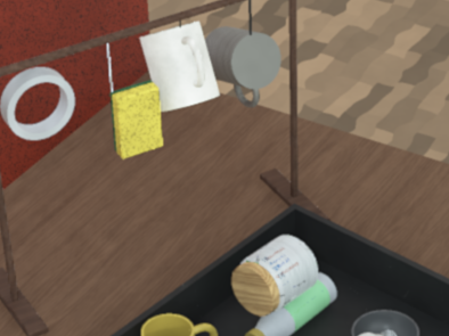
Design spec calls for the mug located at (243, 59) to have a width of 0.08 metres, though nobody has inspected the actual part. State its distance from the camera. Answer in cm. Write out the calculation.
True size ~ 11.5 cm
Edge pixels: (213, 31), (270, 82)
Size in pixels = sqrt((270 - 213)**2 + (82 - 31)**2) = 76 px
Focal length ~ 1580 px
Distance = focal length * true size / size in pixels = 1580 * 11.5 / 76 = 239.1 cm
